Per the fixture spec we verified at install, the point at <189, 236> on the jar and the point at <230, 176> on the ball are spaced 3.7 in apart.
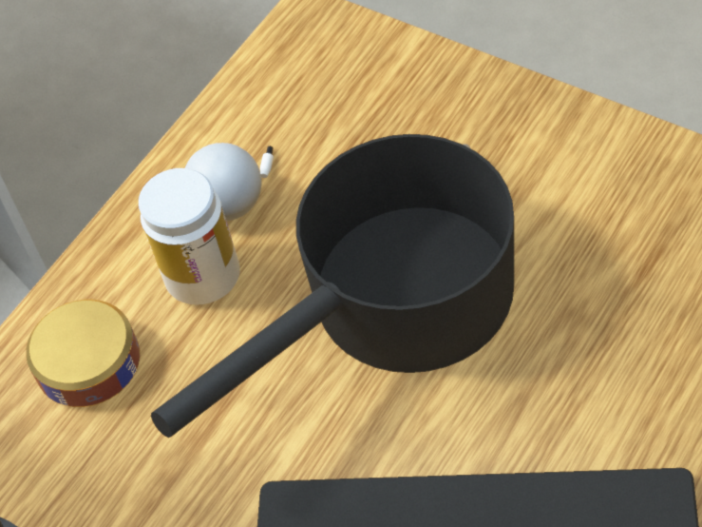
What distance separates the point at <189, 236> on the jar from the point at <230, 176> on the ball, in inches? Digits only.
3.7
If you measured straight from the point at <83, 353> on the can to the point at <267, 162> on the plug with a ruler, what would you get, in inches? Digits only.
9.7
